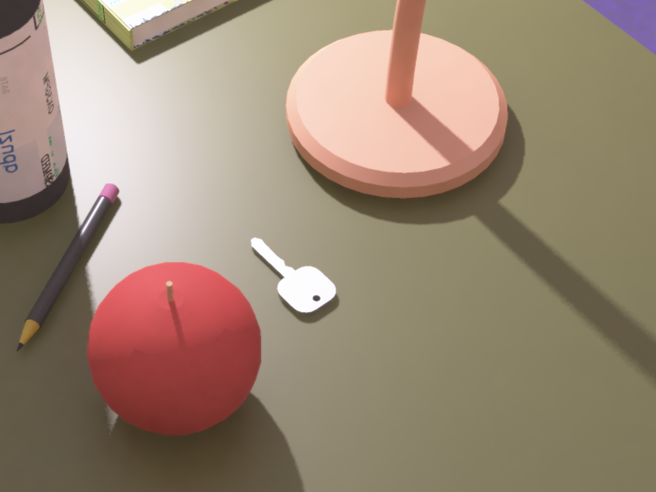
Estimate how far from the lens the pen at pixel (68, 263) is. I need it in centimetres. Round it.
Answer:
66 cm
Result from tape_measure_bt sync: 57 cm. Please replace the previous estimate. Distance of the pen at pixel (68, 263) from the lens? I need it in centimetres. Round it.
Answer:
57 cm
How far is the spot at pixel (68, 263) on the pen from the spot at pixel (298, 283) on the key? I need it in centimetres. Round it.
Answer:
9 cm
